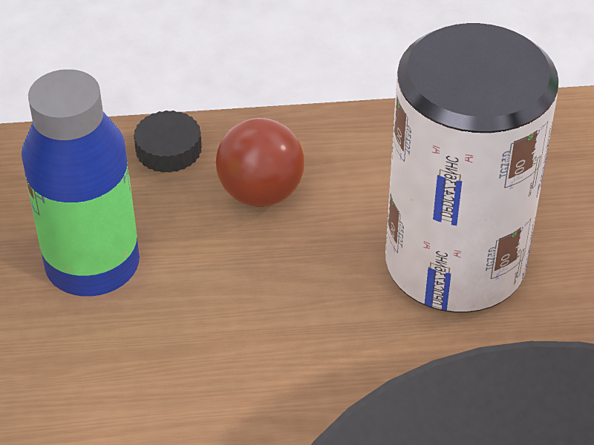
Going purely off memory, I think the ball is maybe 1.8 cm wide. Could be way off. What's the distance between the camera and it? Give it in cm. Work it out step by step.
Actual span ≈ 4.2 cm
Endpoints: (216, 162), (304, 162)
Span in the image = 304 - 216 = 88 px
Focal length ≈ 1420 px
Distance from the camera = focal length · actual span / span in the image = 1420 · 4.2 / 88 = 67.8 cm
